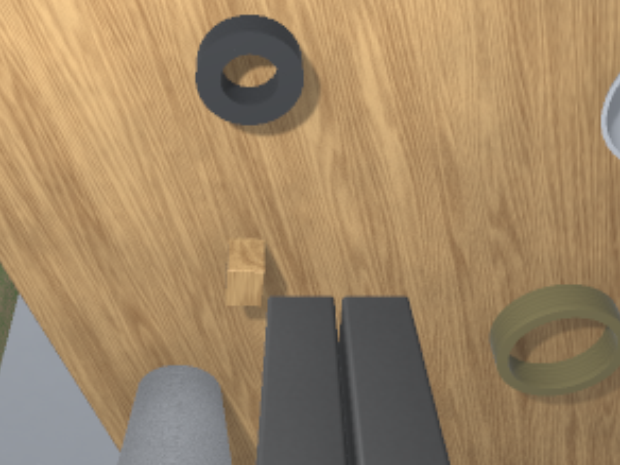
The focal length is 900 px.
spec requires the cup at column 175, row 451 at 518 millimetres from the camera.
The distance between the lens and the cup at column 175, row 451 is 598 millimetres.
